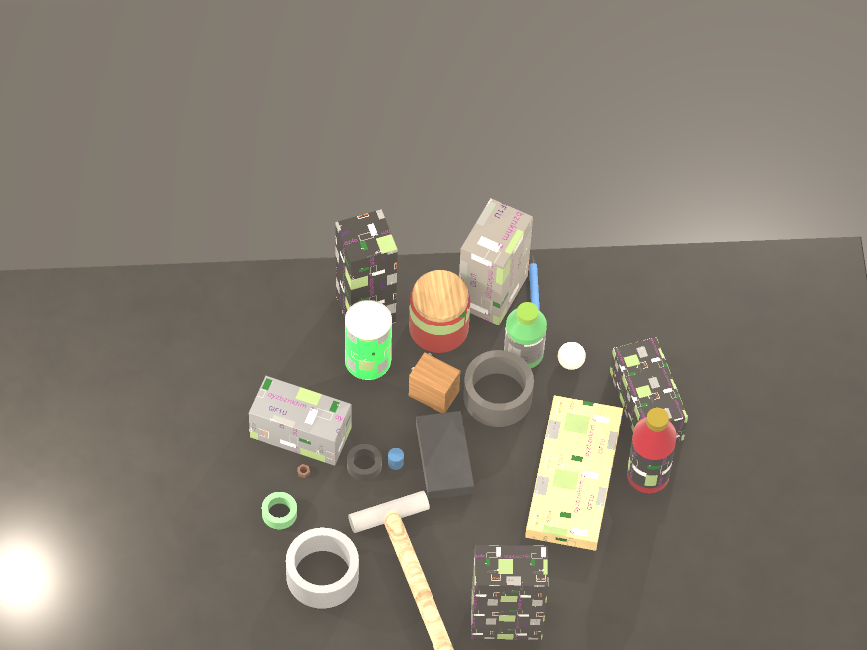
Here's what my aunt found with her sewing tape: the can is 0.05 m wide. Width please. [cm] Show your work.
Physical span ≈ 5.0 cm (given)
Answer: 5.0 cm
